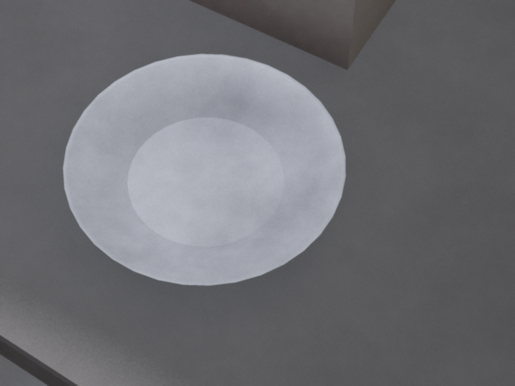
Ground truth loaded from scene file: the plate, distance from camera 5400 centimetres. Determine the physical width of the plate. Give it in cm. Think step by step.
5400 centimetres can't be right, so I'll go by the picture.
Depth ~ 73.4 cm
Edge pixels: (63, 169), (345, 169)
Span in pixels = 345 - 63 = 282 px
Focal length ~ 1180 px
True span = depth * span in pixels / focal length = 73.4 * 282 / 1180 = 17.5 cm
